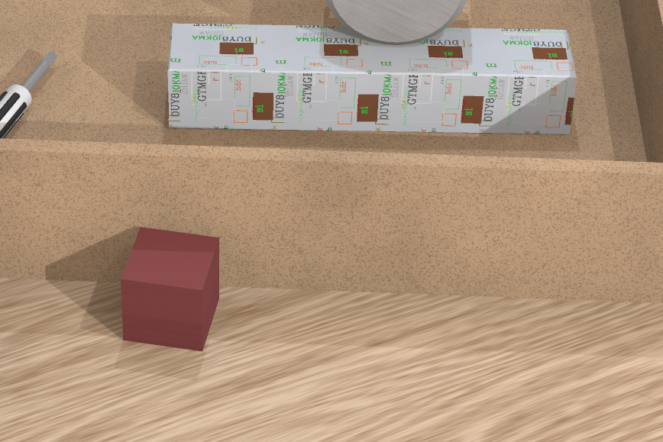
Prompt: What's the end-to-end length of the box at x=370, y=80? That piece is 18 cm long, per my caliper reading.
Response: 18 cm.

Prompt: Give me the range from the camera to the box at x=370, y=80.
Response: 90.6 cm.

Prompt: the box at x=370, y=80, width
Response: 4 cm.

